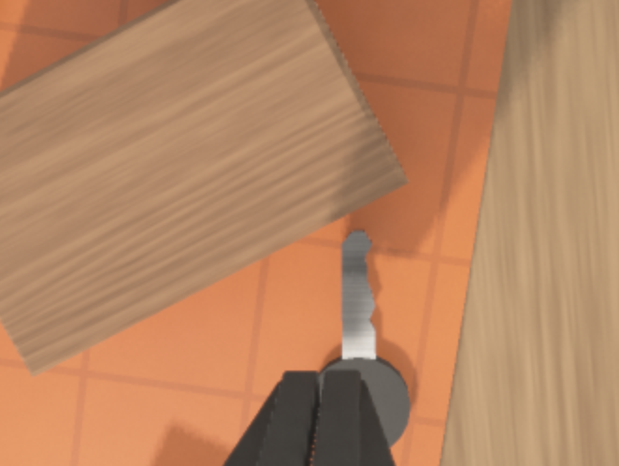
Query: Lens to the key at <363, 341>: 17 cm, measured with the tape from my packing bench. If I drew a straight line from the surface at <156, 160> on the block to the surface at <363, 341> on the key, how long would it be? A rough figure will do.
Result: about 7 cm
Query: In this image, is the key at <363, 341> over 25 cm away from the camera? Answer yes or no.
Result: no
